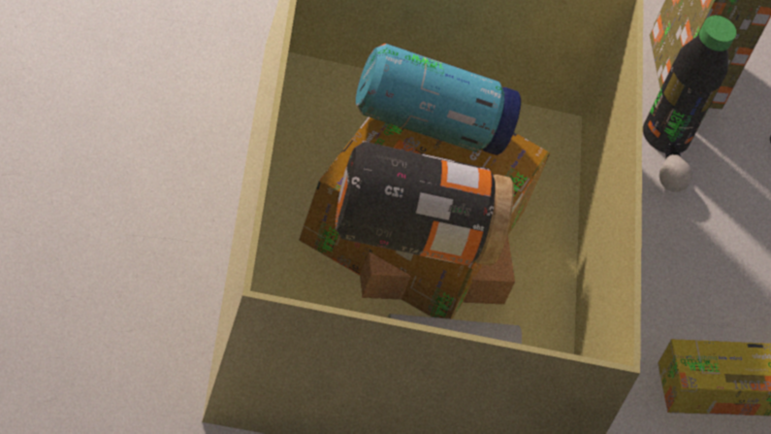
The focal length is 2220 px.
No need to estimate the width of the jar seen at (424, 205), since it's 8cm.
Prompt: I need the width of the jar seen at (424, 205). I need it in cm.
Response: 8

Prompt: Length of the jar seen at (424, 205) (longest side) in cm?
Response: 14

